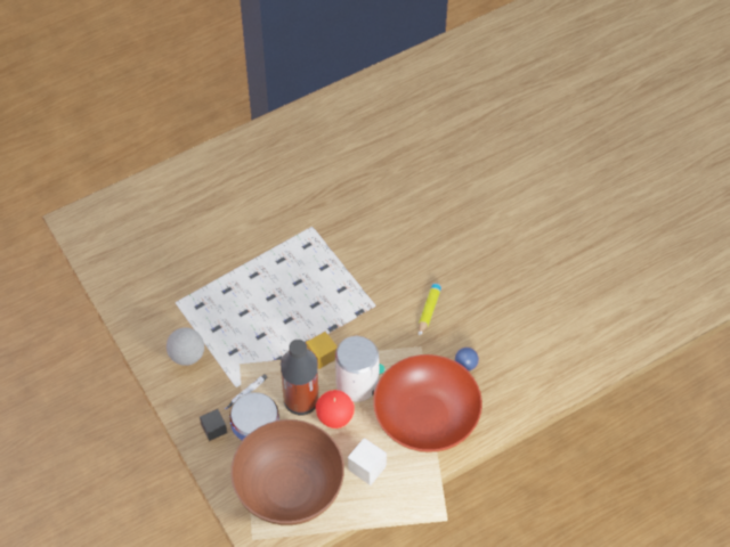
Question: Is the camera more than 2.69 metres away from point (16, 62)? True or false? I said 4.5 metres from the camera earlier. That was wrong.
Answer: true

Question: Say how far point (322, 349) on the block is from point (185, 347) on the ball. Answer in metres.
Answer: 0.24 metres

